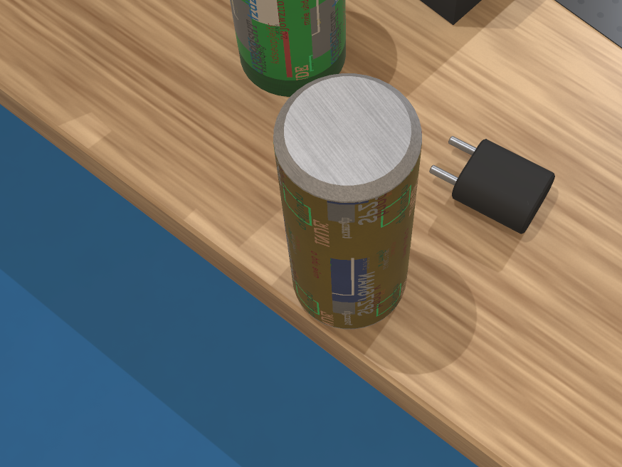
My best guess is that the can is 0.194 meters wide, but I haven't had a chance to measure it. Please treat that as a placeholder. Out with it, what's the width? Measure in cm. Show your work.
Depth ≈ 38.7 cm
Edges: (281, 201), (415, 201)
Span in pixels = 415 - 281 = 134 px
Focal length ≈ 1040 px
Actual span = depth · span in pixels / focal length = 38.7 · 134 / 1040 = 5.0 cm
